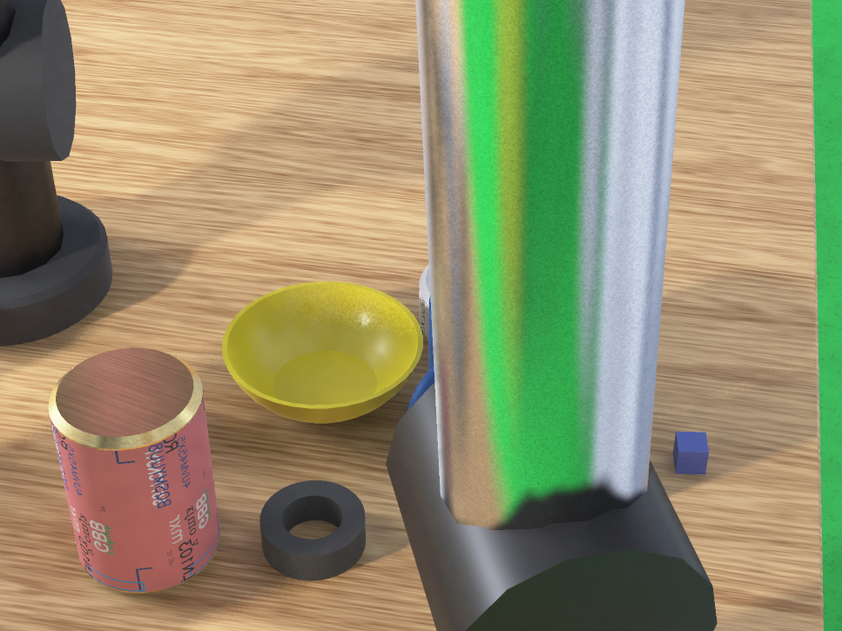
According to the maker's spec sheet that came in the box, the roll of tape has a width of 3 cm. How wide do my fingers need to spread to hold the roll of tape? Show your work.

Actual size = 3.0 cm (as stated)
Answer: 3.0 cm
